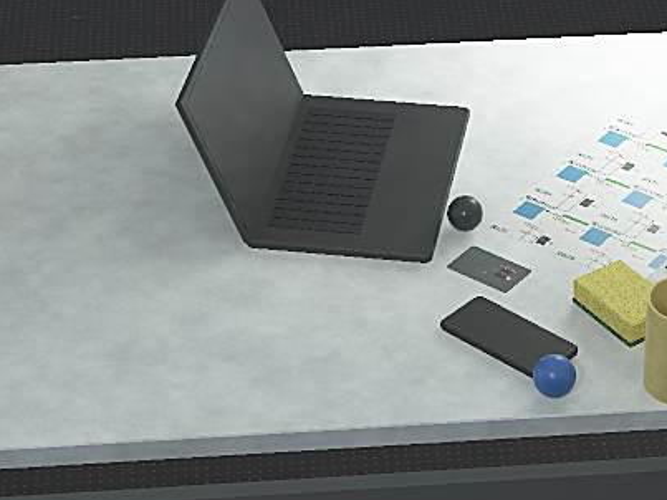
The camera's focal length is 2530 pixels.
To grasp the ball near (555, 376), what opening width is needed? Approximately 0.04 m.
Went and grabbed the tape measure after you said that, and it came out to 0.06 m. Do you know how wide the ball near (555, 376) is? 0.06 m wide.
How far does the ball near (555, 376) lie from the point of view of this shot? The depth is 3.66 m.
